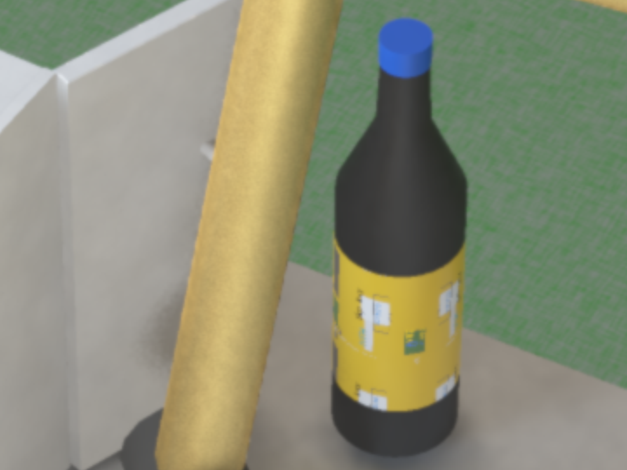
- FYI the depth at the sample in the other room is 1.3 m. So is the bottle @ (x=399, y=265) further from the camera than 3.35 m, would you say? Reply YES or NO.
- NO
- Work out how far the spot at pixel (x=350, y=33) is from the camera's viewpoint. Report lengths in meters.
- 4.31 m
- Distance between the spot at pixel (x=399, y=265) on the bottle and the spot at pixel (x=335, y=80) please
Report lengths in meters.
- 1.45 m
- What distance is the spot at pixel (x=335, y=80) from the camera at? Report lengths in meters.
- 4.27 m
